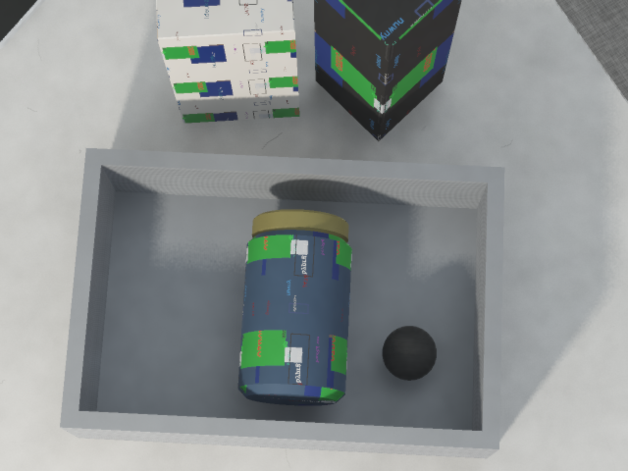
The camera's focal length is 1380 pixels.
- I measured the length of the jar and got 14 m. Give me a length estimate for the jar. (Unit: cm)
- About 13.9 cm, going by the photo. Is 14 m a typo?
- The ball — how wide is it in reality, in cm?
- Approx. 3.8 cm
